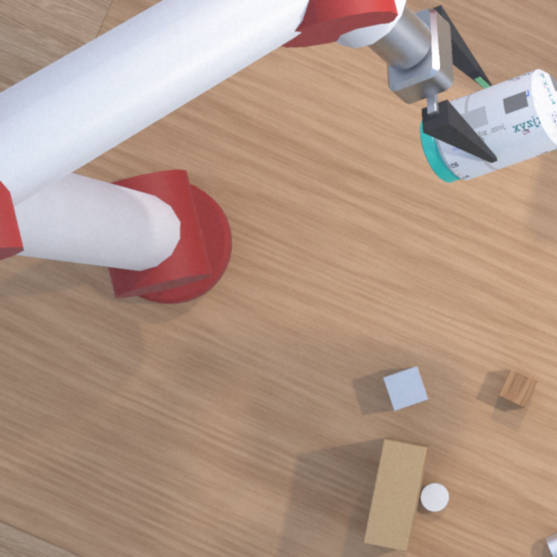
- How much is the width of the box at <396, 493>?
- 0.05 m
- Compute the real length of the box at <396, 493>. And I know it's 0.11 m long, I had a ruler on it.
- 0.11 m
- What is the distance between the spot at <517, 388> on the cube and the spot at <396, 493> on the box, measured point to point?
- 0.17 m
